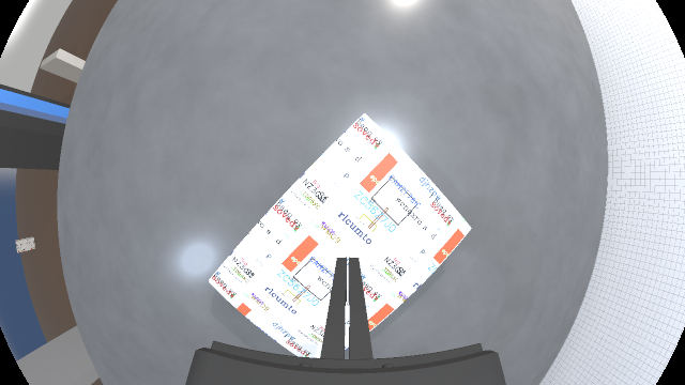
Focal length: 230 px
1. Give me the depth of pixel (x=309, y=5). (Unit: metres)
0.21 m
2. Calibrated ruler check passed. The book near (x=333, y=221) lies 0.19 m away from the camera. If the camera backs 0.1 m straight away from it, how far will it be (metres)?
0.29 m
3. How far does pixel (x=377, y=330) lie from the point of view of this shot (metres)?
0.22 m
